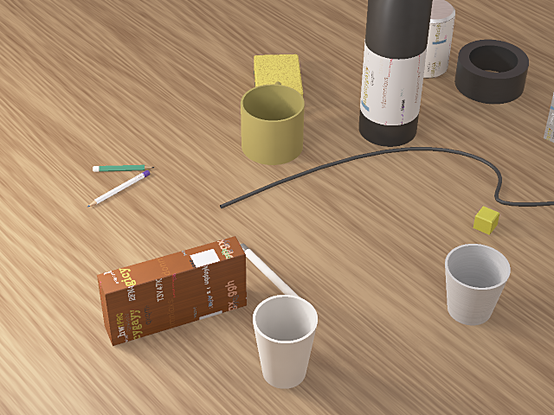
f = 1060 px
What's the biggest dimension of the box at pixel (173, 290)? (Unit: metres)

about 0.18 metres

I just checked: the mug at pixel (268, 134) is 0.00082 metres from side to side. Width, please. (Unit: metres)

It looks closer to 0.09 metres, so I'd double-check that 0.00082 metres.

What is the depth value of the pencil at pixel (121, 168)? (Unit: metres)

about 1.52 metres

